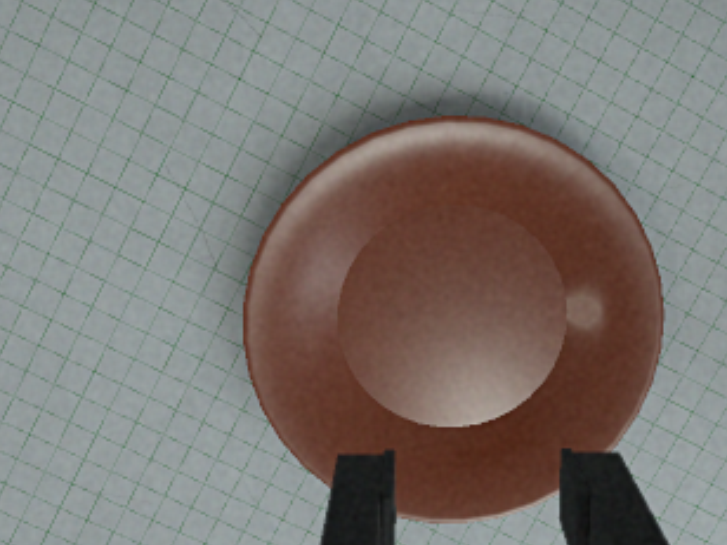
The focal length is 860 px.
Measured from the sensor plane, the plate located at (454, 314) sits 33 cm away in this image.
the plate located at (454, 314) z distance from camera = 33 cm
